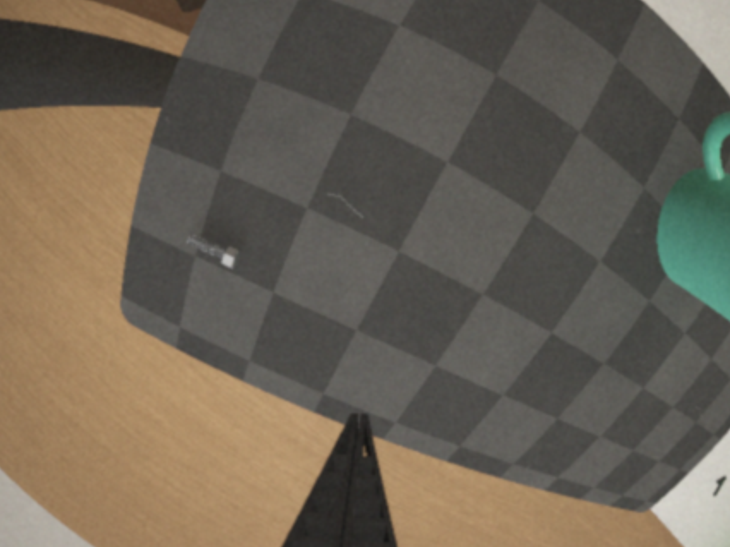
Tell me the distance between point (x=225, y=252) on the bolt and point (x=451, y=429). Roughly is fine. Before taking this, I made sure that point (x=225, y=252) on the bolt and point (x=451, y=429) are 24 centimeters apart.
The Euclidean distance from point (x=225, y=252) on the bolt to point (x=451, y=429) measures 24 centimeters.
